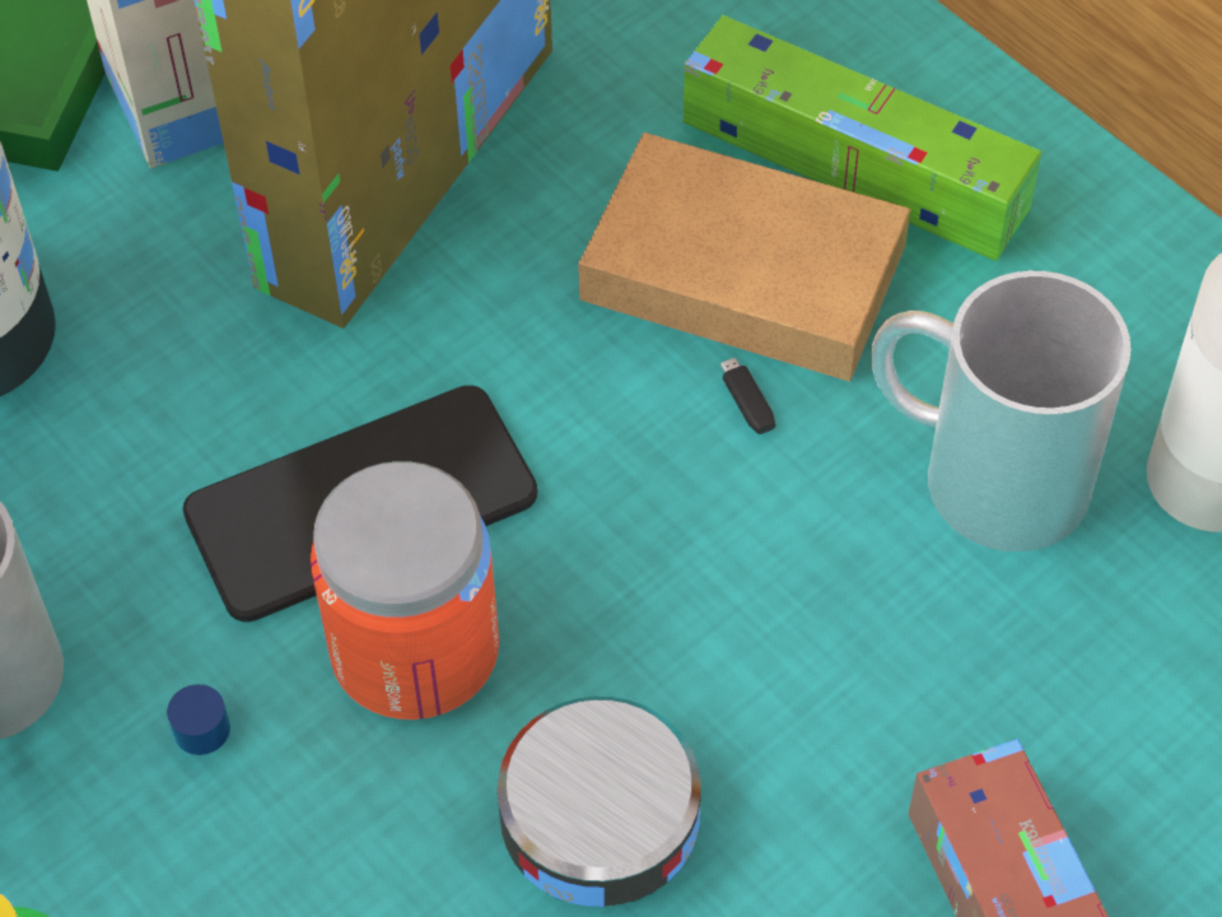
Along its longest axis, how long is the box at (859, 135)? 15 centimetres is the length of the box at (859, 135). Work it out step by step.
Actual size: about 15.0 cm (from the question)
There's nothing to calculate: the length is 15.0 cm.
